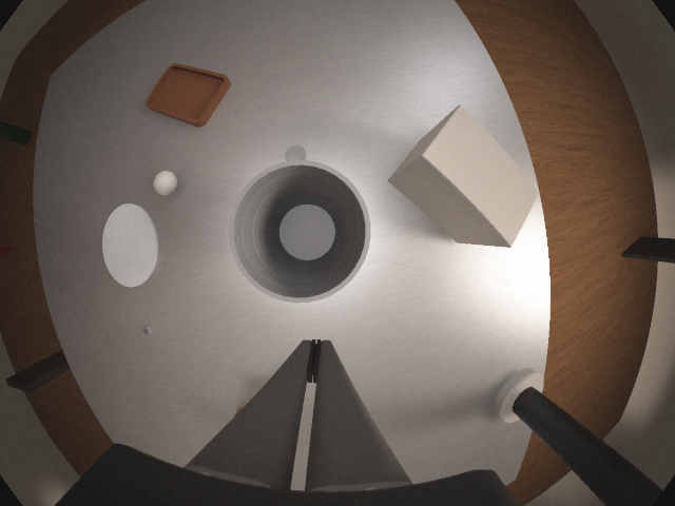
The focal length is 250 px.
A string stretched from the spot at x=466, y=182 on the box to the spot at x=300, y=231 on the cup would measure 146 millimeters.
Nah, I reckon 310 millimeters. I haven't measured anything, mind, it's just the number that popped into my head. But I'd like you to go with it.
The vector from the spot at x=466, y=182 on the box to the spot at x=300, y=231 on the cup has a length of 146 millimeters.
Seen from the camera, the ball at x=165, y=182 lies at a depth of 195 millimeters.
